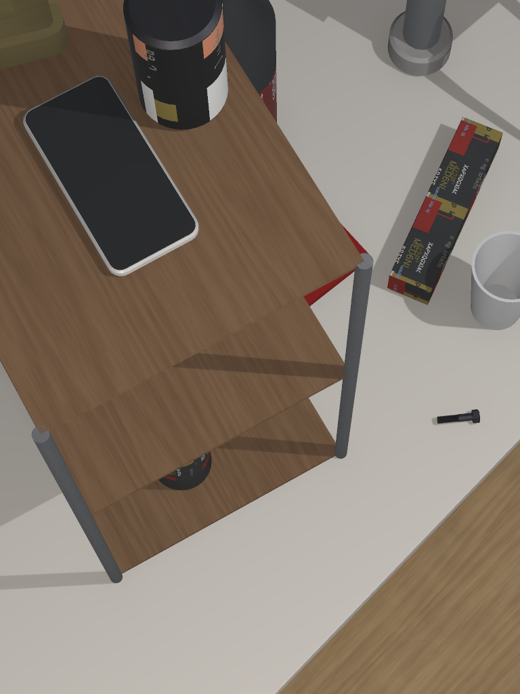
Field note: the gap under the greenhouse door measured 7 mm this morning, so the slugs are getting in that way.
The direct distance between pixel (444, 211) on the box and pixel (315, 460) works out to 294 mm.
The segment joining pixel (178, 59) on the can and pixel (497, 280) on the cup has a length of 671 mm.
